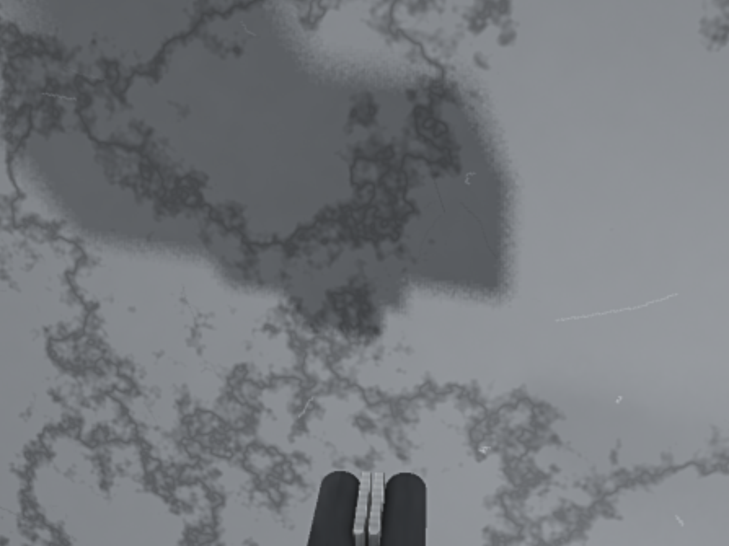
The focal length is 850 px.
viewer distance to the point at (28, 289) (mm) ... 255
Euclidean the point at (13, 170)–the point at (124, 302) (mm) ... 48
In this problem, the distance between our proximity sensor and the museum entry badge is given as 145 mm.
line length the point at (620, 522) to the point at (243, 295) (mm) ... 121
